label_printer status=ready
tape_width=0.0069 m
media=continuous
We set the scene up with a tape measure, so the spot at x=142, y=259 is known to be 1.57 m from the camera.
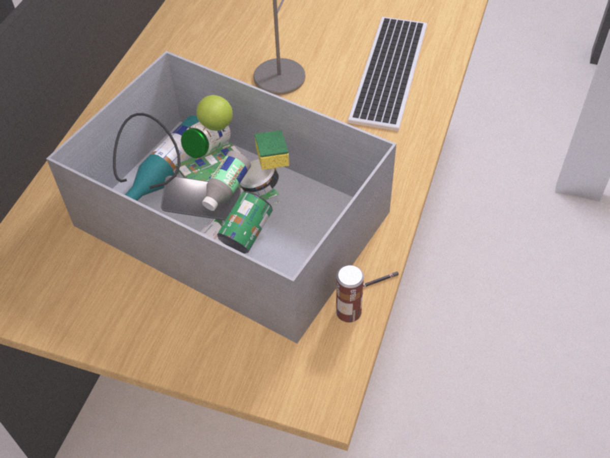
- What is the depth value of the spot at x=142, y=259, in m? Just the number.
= 1.57
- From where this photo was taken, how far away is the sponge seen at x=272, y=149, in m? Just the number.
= 1.53
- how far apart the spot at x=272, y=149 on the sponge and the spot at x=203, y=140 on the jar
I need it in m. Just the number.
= 0.17
